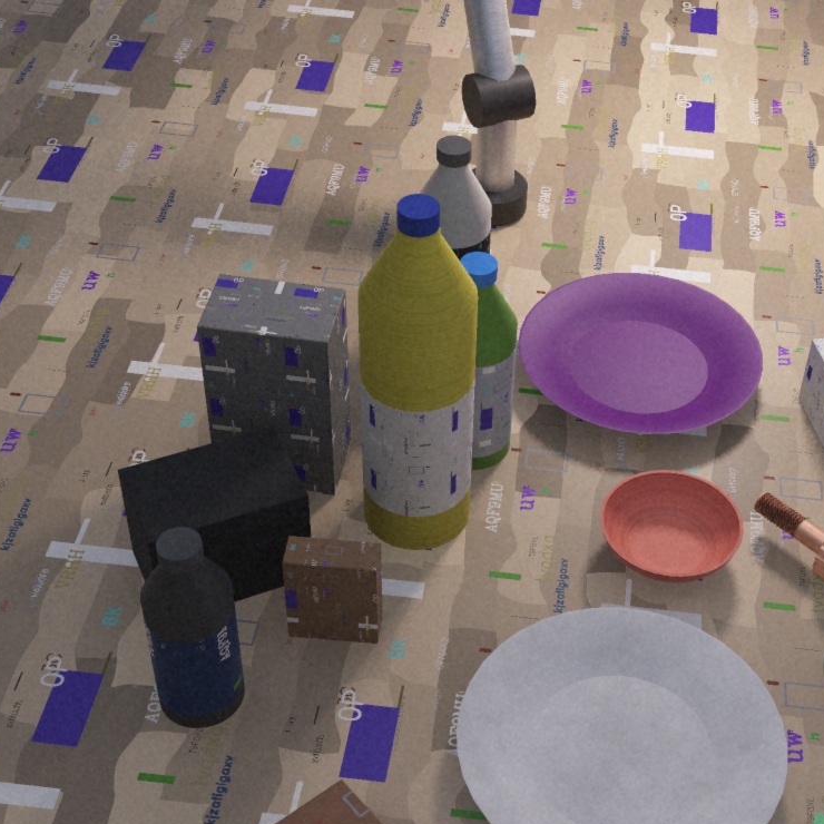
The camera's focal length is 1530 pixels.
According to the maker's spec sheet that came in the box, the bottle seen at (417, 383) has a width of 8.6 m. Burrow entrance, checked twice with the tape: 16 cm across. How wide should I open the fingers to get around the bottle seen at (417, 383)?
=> It looks closer to 8.6 cm, so I'd double-check that 8.6 m.
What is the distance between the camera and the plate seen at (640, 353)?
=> Its depth is about 144.2 cm.
